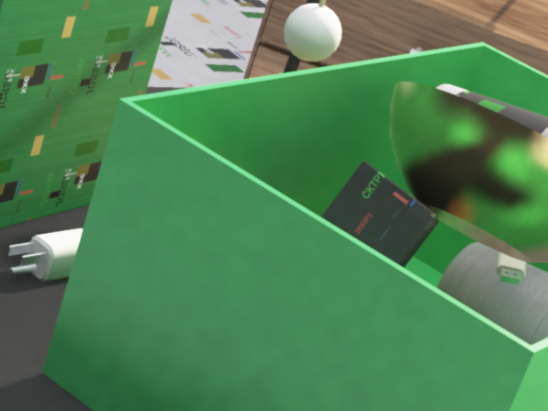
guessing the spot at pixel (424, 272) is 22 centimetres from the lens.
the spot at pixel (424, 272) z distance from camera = 118.9 centimetres
